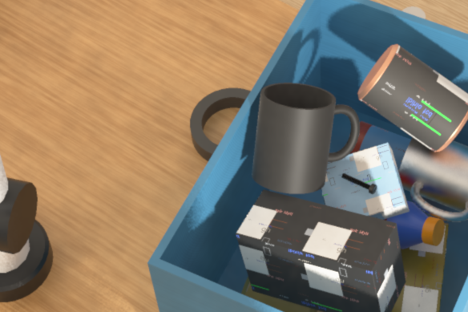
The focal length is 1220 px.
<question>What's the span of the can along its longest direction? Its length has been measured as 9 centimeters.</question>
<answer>9 centimeters end to end.</answer>
